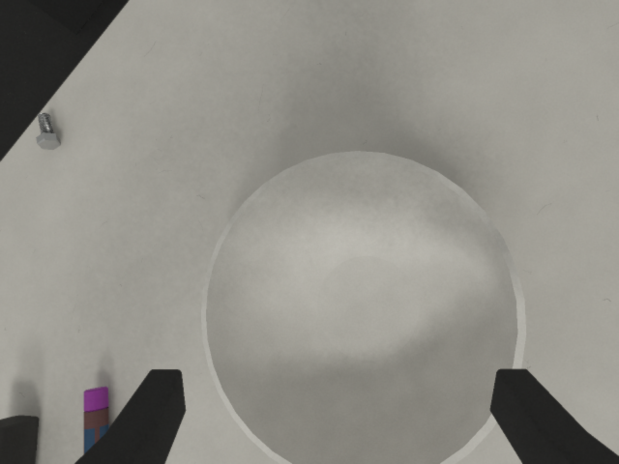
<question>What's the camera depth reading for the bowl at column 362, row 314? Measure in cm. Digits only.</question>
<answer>23</answer>
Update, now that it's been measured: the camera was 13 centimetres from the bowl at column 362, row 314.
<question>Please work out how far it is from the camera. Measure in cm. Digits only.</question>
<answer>13</answer>
